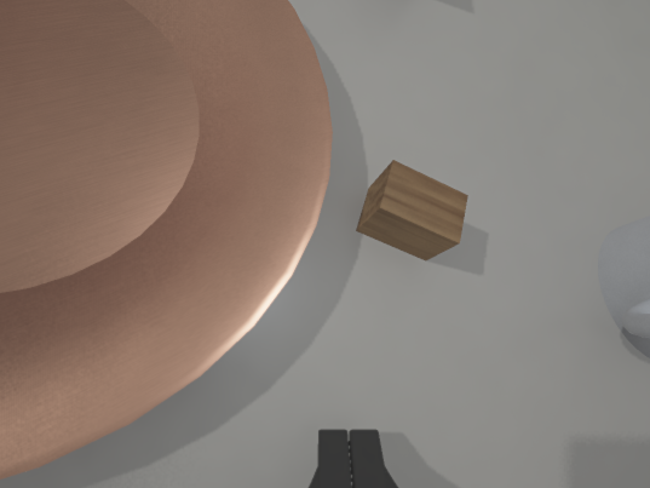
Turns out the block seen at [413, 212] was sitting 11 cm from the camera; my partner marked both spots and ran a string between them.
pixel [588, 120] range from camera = 18.4 cm
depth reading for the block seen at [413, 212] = 11 cm
